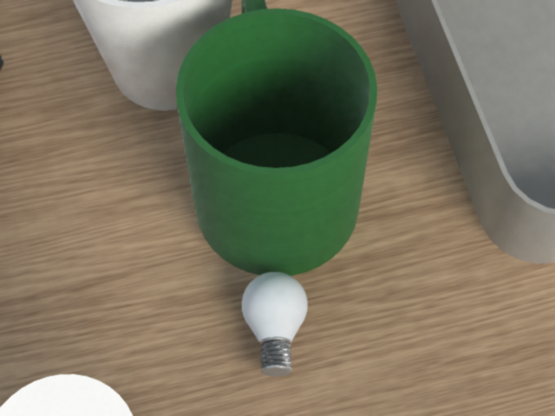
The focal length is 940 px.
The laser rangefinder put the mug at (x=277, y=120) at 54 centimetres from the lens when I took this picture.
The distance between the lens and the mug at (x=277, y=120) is 54 centimetres.
